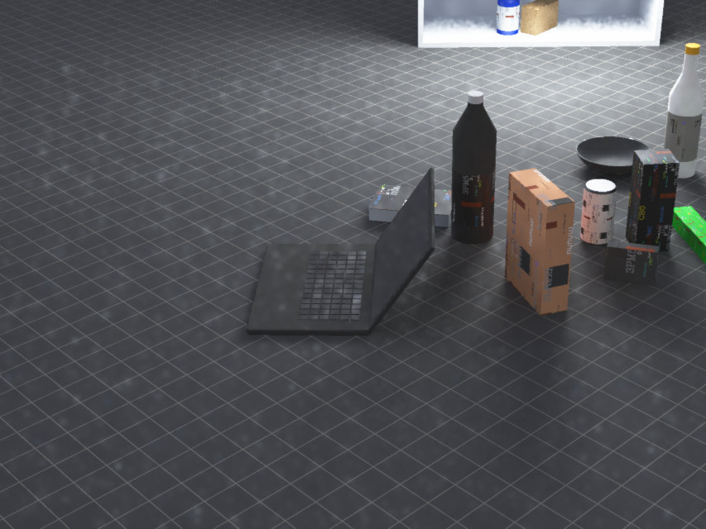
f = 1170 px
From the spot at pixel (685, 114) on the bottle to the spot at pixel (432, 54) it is 3 feet.
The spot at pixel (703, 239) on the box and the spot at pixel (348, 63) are 5 feet apart.
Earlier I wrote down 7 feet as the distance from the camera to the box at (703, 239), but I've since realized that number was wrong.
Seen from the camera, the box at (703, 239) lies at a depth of 8 feet.
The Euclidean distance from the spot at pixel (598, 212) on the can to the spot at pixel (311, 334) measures 2 feet.
